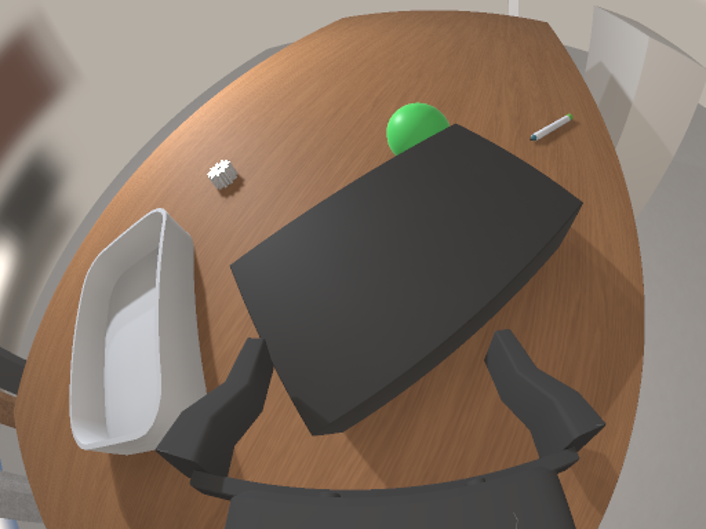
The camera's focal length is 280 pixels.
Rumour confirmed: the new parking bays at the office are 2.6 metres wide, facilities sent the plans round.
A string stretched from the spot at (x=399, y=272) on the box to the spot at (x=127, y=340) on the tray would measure 0.276 metres.
